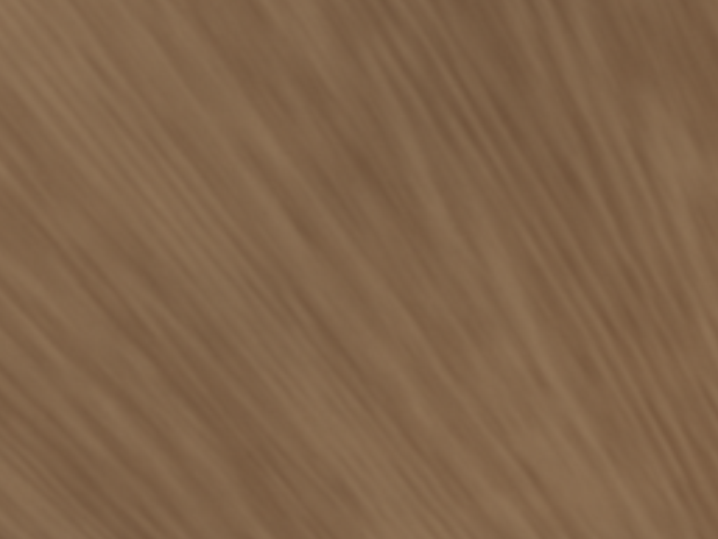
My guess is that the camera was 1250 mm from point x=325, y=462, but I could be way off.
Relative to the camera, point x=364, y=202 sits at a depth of 216 mm.
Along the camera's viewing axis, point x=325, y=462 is 265 mm out.
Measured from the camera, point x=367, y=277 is 228 mm away.
